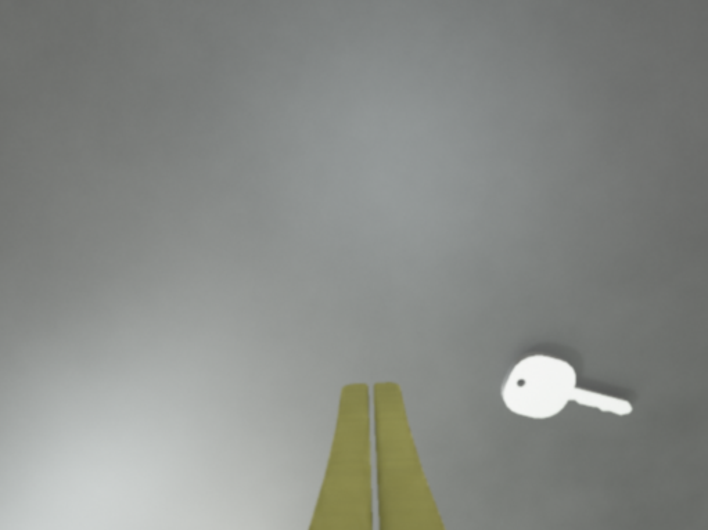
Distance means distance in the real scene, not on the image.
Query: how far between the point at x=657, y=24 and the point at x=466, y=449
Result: They're about 16.8 centimeters apart.
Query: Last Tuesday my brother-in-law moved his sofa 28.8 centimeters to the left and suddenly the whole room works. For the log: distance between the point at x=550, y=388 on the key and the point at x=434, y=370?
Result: Roughly 4.6 centimeters in a straight line.
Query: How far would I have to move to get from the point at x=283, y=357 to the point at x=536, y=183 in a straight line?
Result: Just about 11.2 centimeters.
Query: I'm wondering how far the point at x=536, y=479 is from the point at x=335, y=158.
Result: roughly 15.9 centimeters
